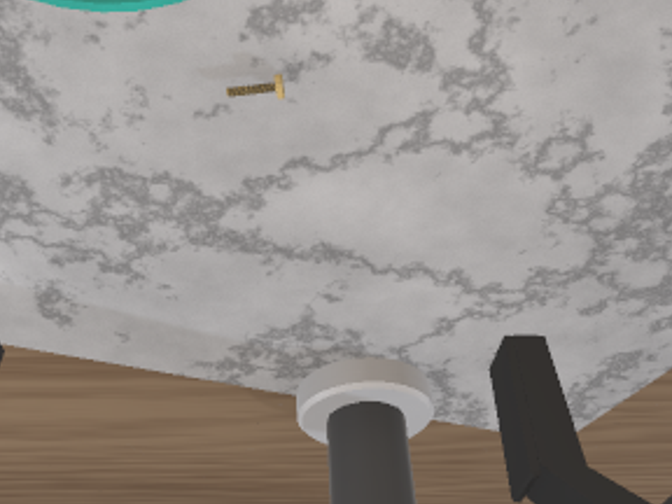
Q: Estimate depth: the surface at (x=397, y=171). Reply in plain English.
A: The surface at (x=397, y=171) sits about 31 centimeters away.
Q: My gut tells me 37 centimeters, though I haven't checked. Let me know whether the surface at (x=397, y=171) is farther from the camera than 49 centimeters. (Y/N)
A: N
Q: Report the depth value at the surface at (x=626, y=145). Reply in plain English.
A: About 31 centimeters.
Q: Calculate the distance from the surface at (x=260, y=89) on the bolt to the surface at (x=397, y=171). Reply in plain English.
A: It's about 8 centimeters.
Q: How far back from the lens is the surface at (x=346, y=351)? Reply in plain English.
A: It's 43 centimeters away.
